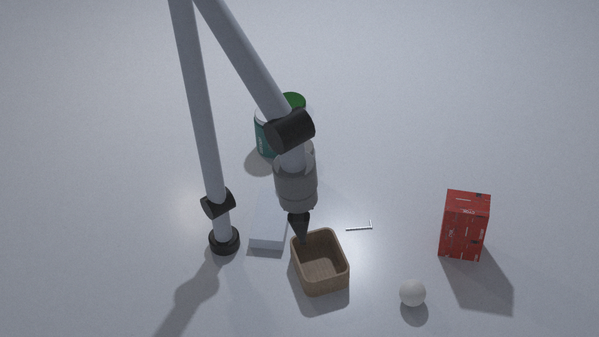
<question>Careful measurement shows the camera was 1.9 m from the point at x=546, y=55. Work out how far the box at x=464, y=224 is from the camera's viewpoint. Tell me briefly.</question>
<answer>Depth: 1.41 m.</answer>
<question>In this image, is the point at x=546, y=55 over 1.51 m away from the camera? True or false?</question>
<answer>True.</answer>
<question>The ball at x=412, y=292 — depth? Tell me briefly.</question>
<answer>Depth: 1.38 m.</answer>
